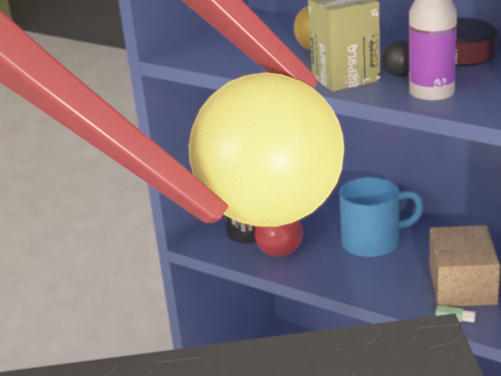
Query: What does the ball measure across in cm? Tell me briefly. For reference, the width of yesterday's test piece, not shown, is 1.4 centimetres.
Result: 3.8 centimetres wide.
